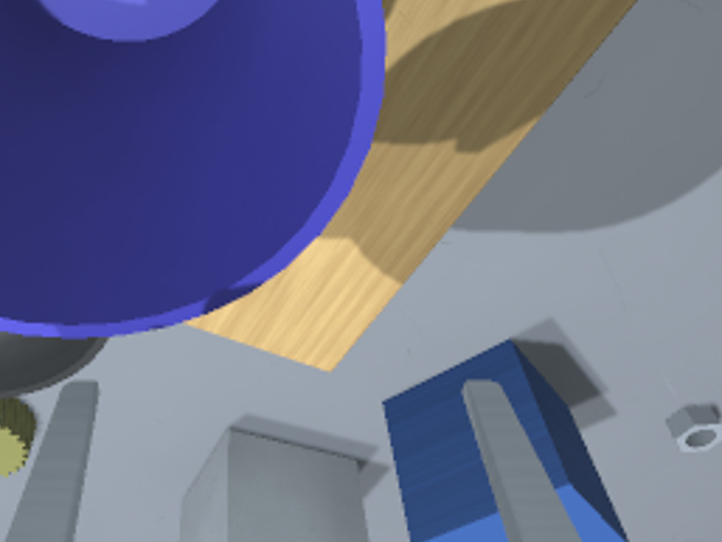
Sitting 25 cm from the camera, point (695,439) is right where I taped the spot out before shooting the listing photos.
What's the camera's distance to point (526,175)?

Approx. 17.8 cm.

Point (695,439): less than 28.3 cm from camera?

Yes.

